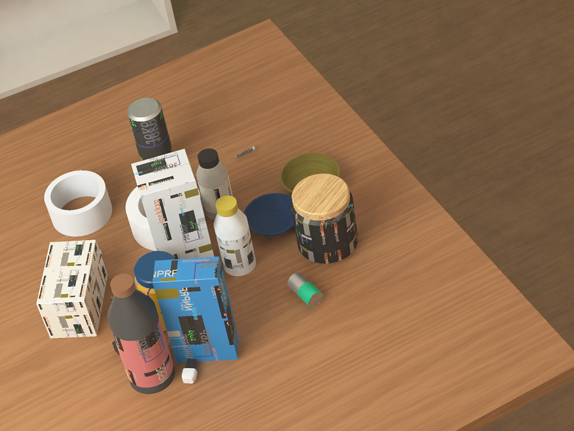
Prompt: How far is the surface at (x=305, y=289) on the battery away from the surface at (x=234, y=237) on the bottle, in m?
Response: A string stretched from the surface at (x=305, y=289) on the battery to the surface at (x=234, y=237) on the bottle would measure 0.12 metres.

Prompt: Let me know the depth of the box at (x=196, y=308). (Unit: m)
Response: The box at (x=196, y=308) has a depth from the camera of 1.76 metres.

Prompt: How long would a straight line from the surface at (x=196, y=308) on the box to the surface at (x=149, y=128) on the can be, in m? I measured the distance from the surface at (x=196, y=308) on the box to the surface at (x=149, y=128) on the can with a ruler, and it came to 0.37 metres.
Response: Measured in 3D, the distance from the surface at (x=196, y=308) on the box to the surface at (x=149, y=128) on the can is 0.37 metres.

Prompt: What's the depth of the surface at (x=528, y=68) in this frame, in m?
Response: The depth at the surface at (x=528, y=68) is 3.38 metres.

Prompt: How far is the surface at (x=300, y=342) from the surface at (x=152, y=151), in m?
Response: As the crow flies, the surface at (x=300, y=342) to the surface at (x=152, y=151) is 0.41 metres.

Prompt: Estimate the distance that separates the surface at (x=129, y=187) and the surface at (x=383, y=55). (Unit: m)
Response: Between the surface at (x=129, y=187) and the surface at (x=383, y=55), the distance is 1.54 metres.

